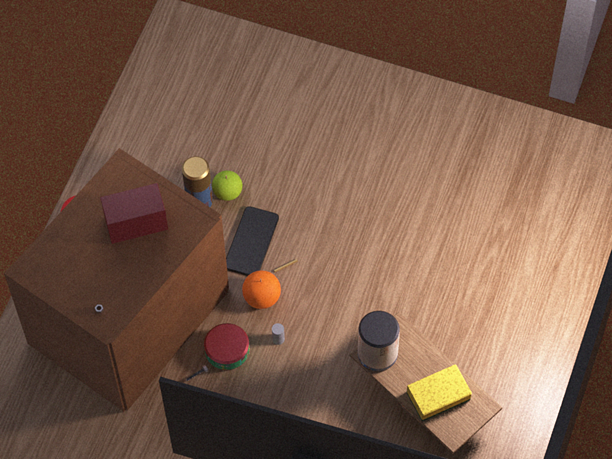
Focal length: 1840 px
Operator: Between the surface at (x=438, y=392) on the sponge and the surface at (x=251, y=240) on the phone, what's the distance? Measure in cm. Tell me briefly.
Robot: Roughly 52 cm.
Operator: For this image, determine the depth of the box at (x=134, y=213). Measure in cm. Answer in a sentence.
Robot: I'd say 322 cm.
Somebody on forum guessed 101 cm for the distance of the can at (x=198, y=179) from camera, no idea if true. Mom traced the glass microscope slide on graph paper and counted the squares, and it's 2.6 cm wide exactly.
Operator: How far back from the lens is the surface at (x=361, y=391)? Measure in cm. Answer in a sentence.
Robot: I'd estimate 345 cm.
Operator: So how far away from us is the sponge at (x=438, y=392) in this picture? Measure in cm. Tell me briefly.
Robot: Roughly 333 cm from the viewpoint.
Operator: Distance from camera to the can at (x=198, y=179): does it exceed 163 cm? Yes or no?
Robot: yes
